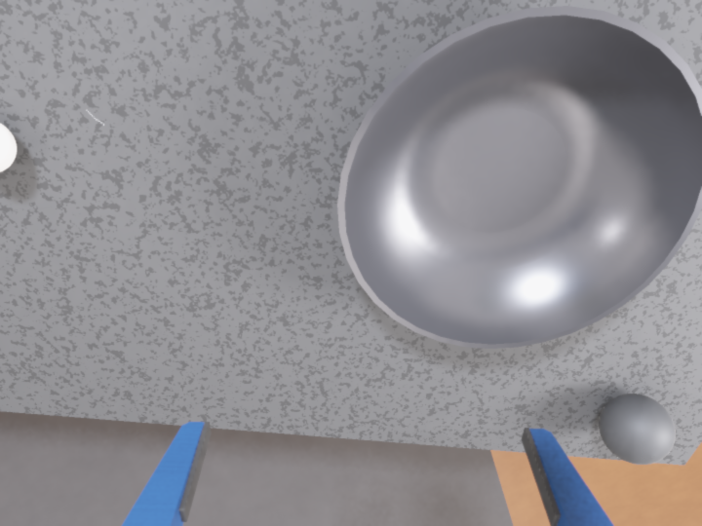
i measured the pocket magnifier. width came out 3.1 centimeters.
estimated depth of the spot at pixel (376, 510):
67.2 centimeters
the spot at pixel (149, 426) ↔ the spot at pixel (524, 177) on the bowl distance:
63.4 centimeters
